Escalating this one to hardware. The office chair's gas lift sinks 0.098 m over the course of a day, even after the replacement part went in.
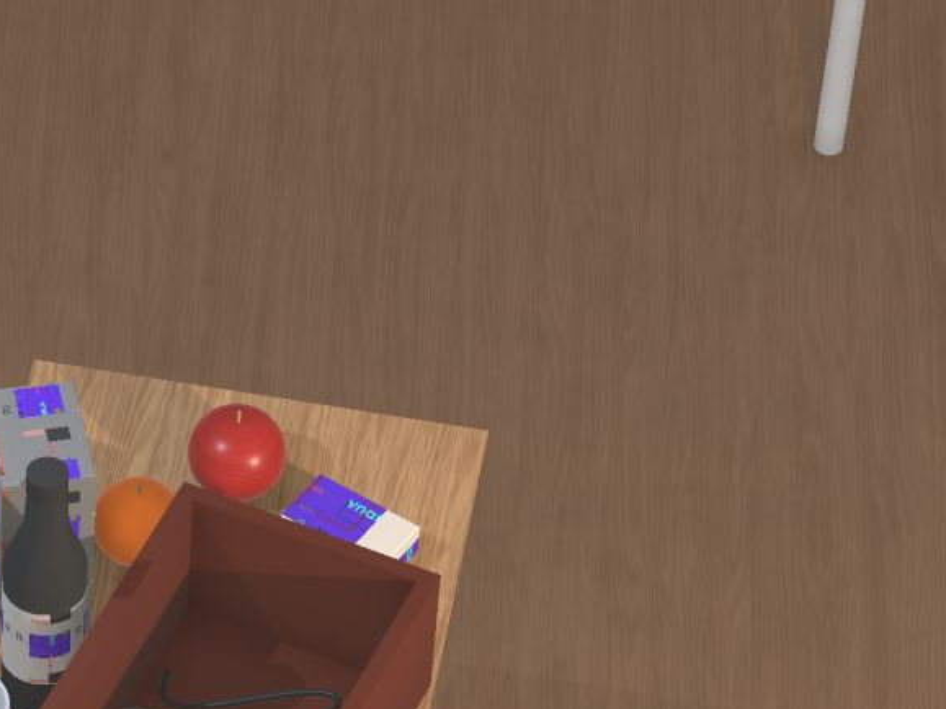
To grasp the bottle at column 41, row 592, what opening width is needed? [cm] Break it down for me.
Depth ≈ 460.1 cm
Endpoints: (2, 588), (85, 589)
Apparent size = √((85 - 2)² + (589 - 588)²) = 83 px
Focal length ≈ 6560 px
True size = depth × apparent size / focal length = 460.1 × 83 / 6560 = 5.8 cm
